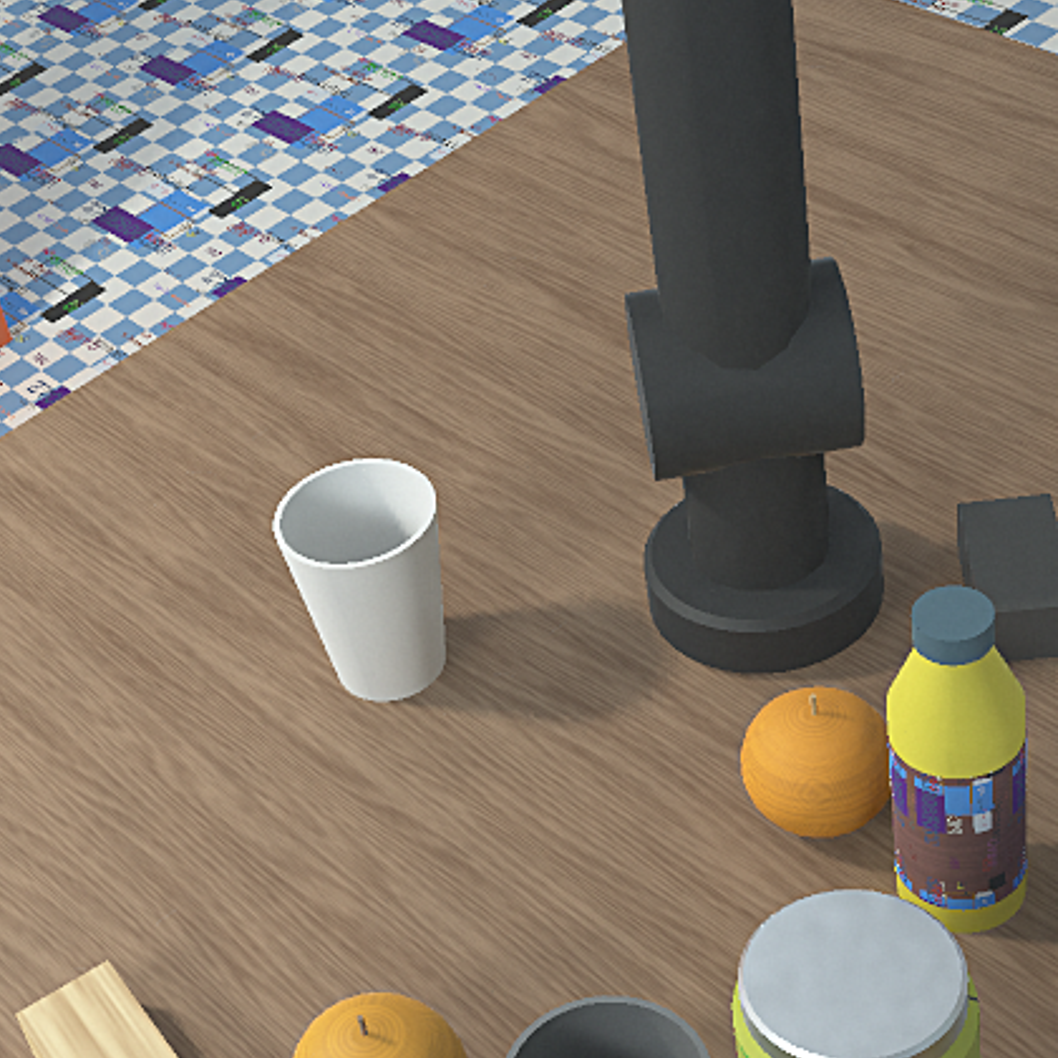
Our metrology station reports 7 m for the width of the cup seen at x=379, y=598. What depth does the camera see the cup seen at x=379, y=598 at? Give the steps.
7 m can't be right, so I'll go by the picture.
Physical size: about 6.6 cm
Opposite edges: (299, 584), (440, 575)
Apparent size = sqrt((440 - 299)^2 + (584 - 575)^2) = 141 px
Focal length: about 2390 px
Distance from the camera = focal length * physical size / apparent size = 2390 * 6.6 / 141 = 111.9 cm
